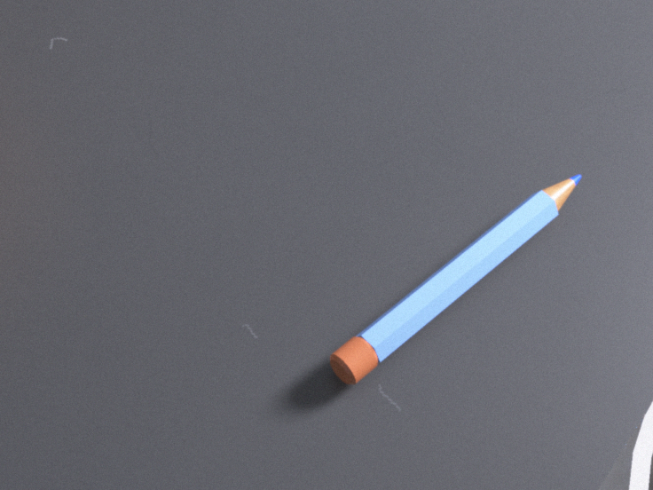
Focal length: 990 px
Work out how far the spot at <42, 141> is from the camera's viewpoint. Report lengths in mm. 306 millimeters
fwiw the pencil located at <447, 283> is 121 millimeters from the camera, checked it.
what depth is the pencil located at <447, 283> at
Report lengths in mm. 121 millimeters
